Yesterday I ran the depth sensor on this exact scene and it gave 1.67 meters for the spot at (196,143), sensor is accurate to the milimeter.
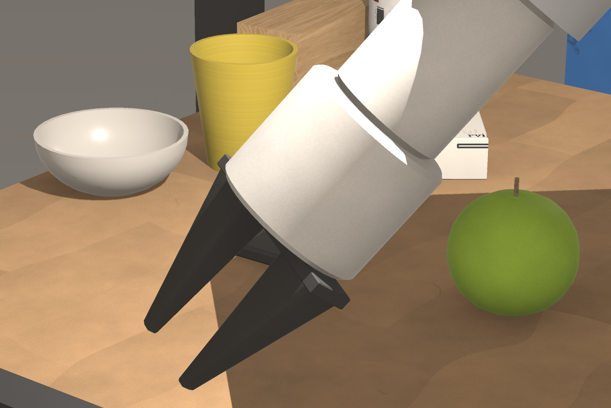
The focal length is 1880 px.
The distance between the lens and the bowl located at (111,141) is 1.614 meters.
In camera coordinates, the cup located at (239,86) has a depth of 1.557 meters.
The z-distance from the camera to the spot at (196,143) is 1.67 meters.
